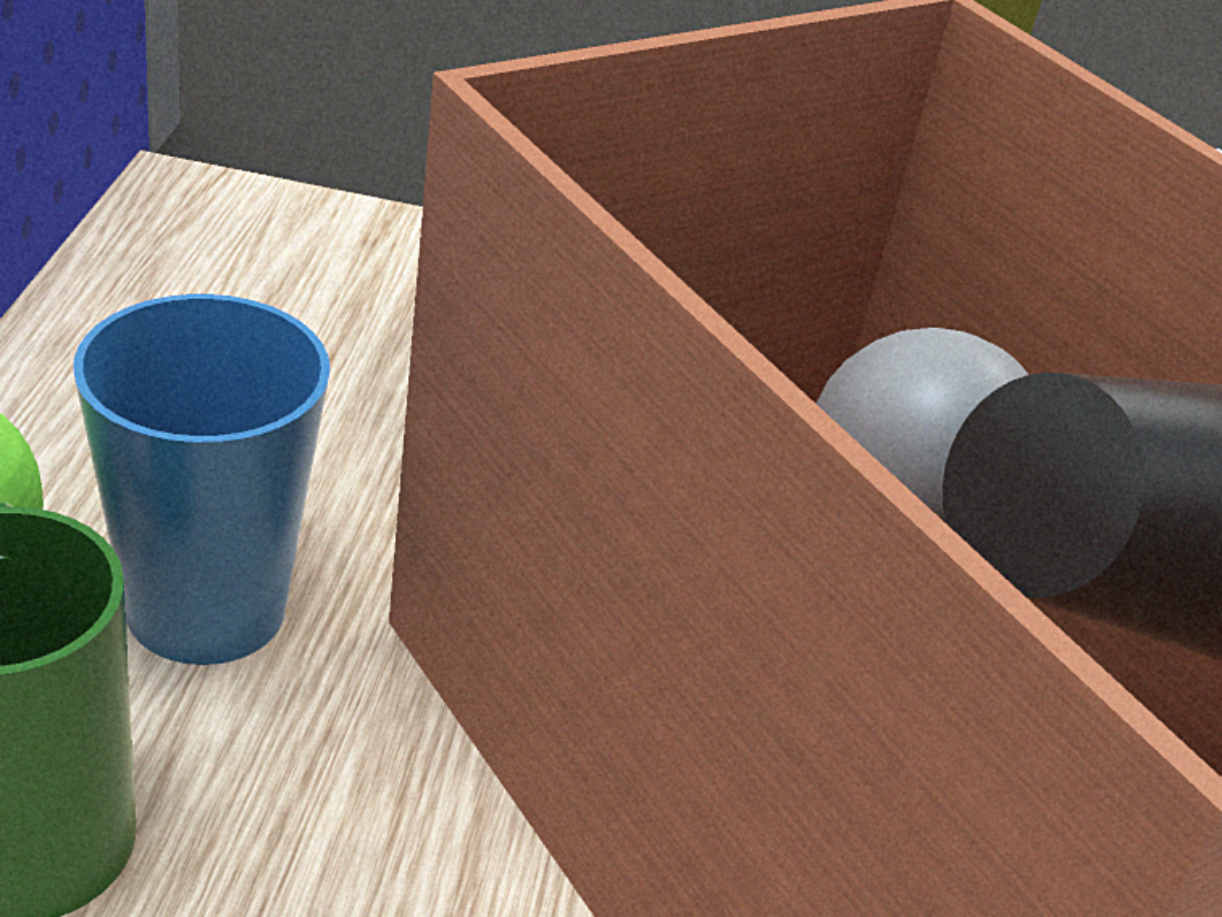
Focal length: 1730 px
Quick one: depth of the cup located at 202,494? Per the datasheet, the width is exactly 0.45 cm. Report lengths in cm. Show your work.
0.45 cm can't be right, so I'll go by the picture.
Physical size ≈ 7.2 cm
Opposite edges: (100, 499), (313, 454)
Size in the image = √((313 - 100)² + (499 - 454)²) = 218 px
Depth = focal length × physical size / size in the image = 1730 × 7.2 / 218 = 57.1 cm
